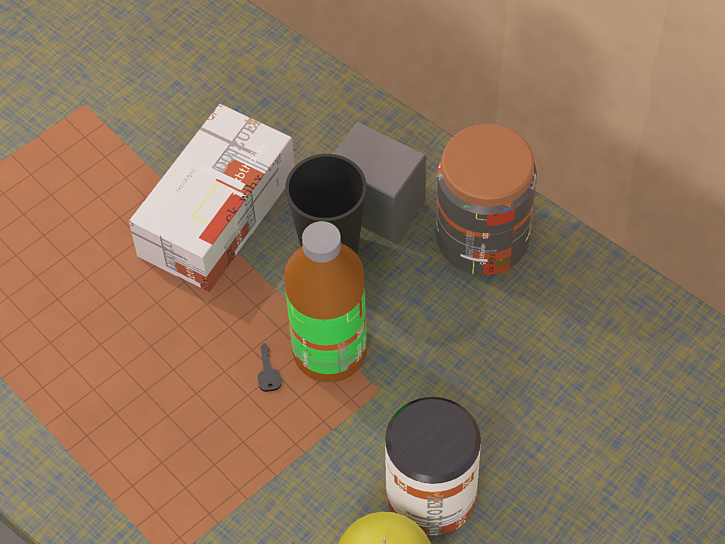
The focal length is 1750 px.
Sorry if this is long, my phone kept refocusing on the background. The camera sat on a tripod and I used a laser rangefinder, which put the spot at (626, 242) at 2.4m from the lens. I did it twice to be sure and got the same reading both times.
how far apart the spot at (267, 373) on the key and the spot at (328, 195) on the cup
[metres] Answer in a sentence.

The 3D distance between the spot at (267, 373) on the key and the spot at (328, 195) on the cup comes to 0.21m.

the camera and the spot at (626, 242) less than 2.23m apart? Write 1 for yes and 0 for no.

0

